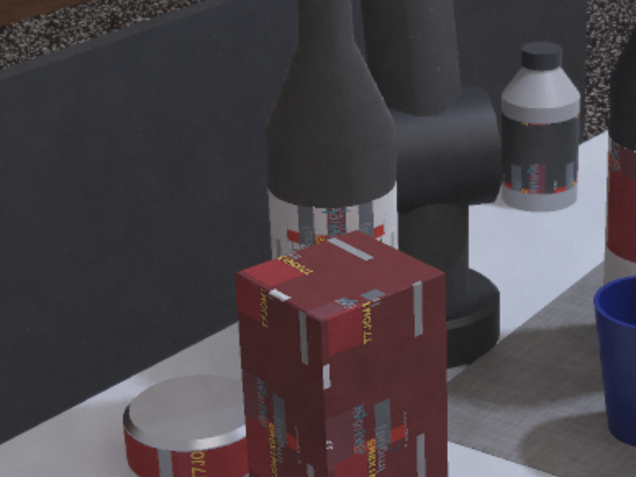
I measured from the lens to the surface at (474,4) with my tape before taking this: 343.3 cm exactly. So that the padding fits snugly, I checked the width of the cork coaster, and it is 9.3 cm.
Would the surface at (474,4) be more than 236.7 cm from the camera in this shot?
yep
